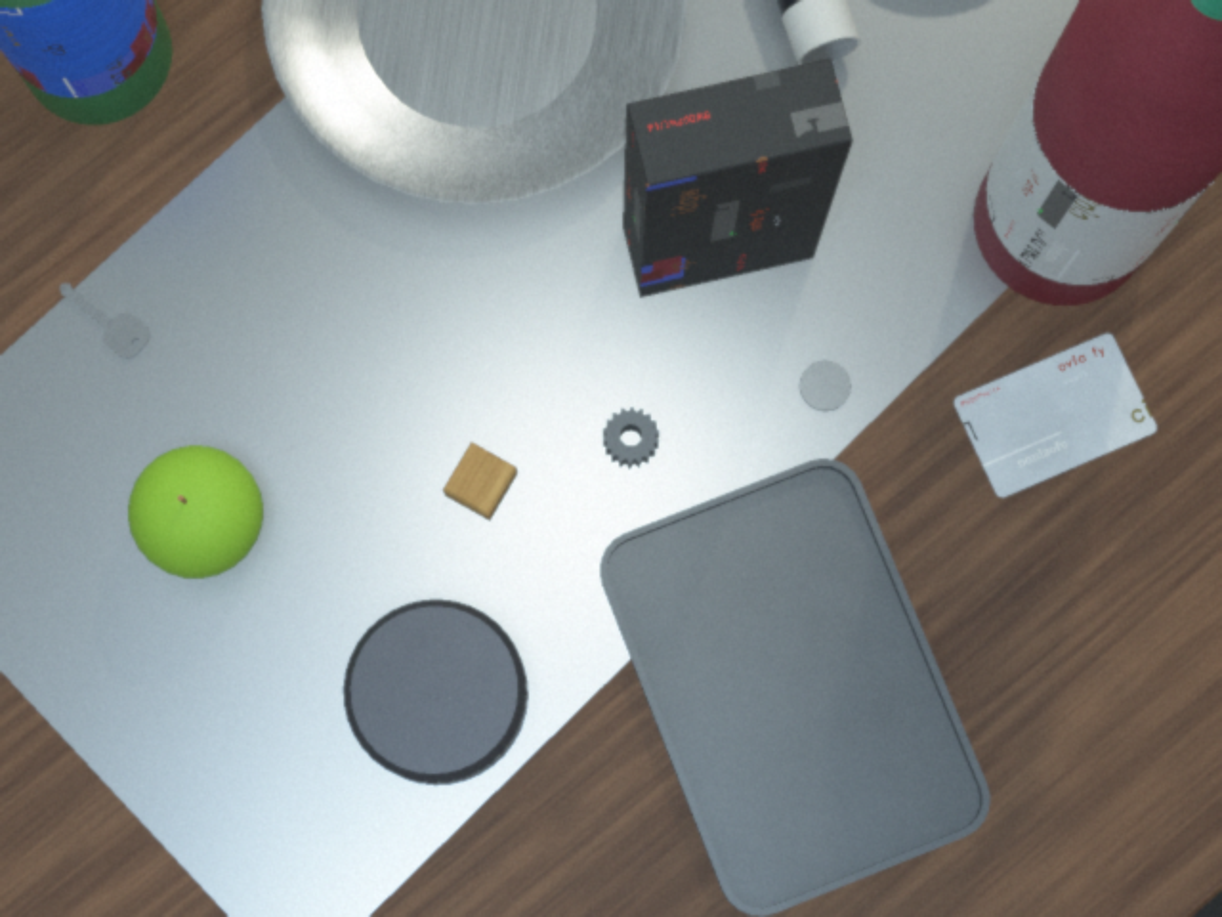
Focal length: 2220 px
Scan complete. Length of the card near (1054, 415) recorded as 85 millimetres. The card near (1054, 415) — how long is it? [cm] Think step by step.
True size = 8.5 cm (as stated)
So the length is 8.5 cm.
